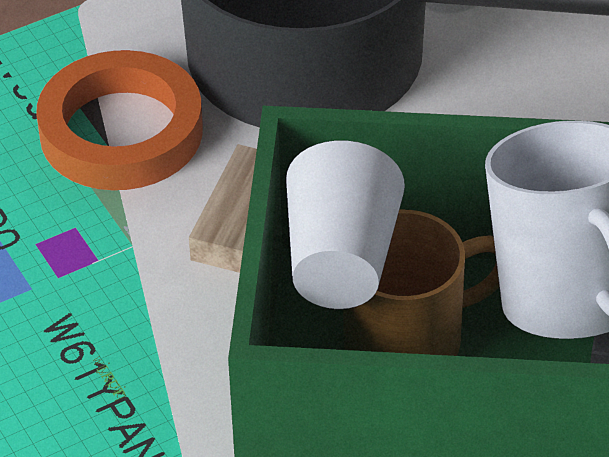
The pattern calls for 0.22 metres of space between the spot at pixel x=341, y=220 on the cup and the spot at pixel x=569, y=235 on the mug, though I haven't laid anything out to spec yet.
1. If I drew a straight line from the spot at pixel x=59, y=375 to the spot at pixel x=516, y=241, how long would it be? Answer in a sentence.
Taking depth into account, the spot at pixel x=59, y=375 and the spot at pixel x=516, y=241 are 0.3 metres apart.
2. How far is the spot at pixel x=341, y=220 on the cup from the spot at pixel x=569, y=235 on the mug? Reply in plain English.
Straight-line distance, the spot at pixel x=341, y=220 on the cup to the spot at pixel x=569, y=235 on the mug: 0.13 metres.
